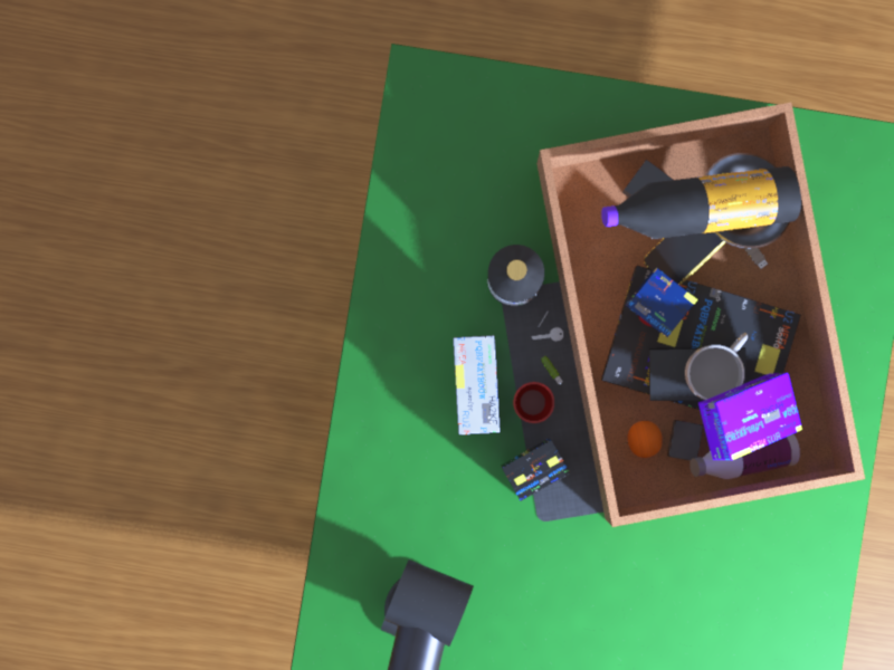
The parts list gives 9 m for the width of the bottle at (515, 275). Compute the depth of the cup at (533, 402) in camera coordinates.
about 403 cm
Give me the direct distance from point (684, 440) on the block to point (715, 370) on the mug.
about 13 cm
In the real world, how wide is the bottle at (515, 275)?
About 9 cm, going by the photo. Is 9 m a typo?
